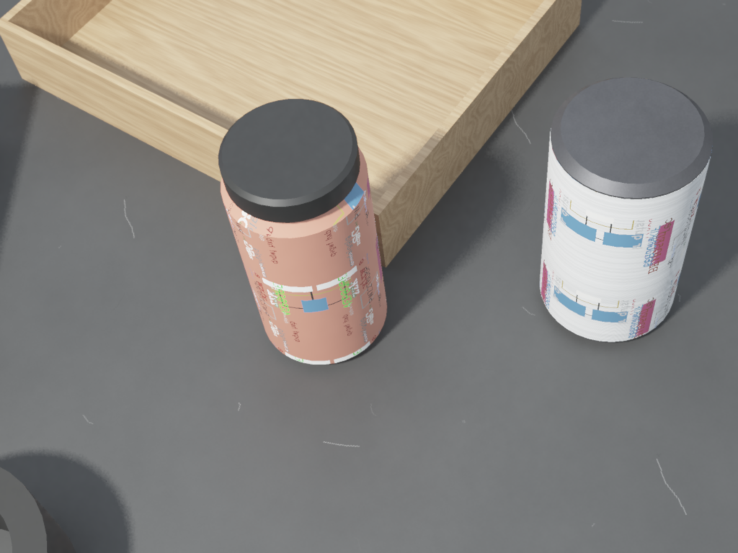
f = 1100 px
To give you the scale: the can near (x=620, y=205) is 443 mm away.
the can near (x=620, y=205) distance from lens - 443 mm
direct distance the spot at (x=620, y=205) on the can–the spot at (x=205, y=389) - 224 mm
